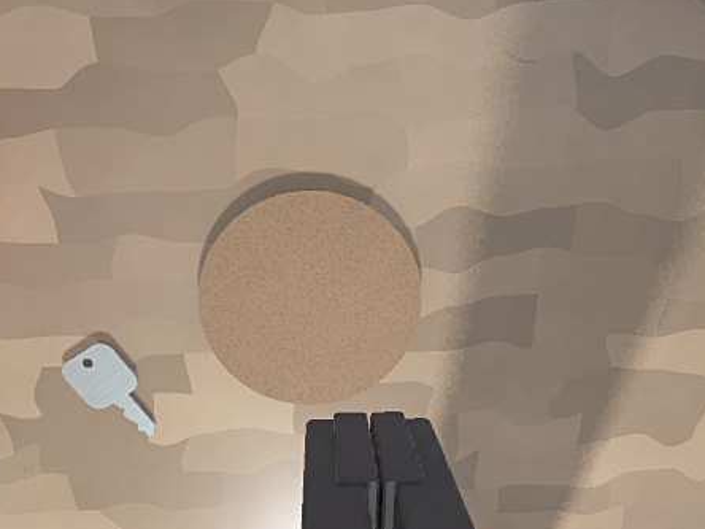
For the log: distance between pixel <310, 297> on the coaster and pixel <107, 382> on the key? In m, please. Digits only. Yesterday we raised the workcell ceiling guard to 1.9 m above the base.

0.087

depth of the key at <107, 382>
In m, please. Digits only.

0.186

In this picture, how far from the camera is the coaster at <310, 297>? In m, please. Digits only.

0.186

